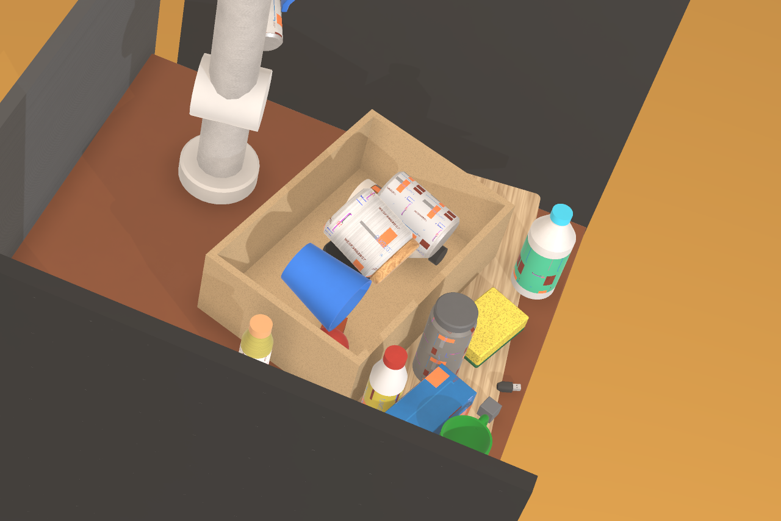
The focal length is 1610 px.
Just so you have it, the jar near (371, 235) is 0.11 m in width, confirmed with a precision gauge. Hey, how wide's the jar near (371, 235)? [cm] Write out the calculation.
True size ≈ 11.0 cm (as stated)
Answer: 11.0 cm
